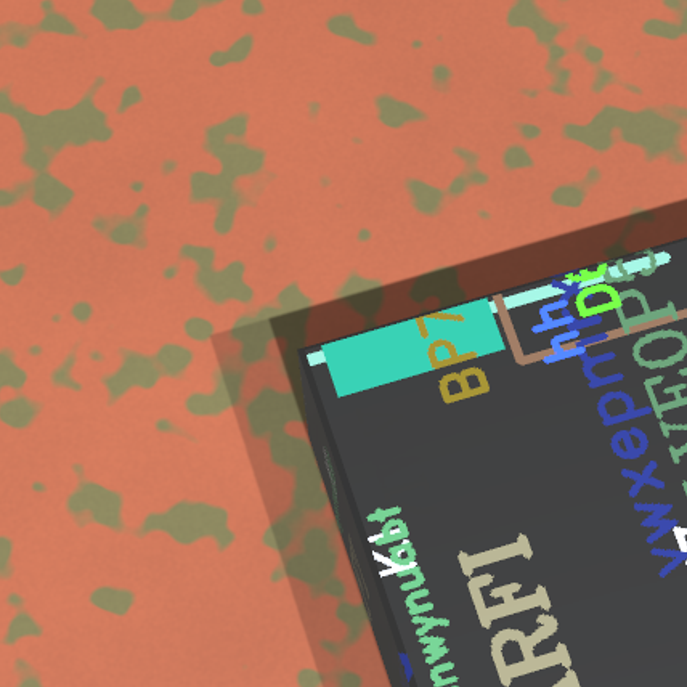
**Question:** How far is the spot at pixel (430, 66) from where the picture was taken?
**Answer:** 0.429 meters

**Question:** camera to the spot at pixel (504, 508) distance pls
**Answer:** 0.369 meters

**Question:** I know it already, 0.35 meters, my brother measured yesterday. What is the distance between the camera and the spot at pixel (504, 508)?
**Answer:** 0.35 meters

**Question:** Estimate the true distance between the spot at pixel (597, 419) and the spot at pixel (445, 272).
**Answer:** 0.046 meters

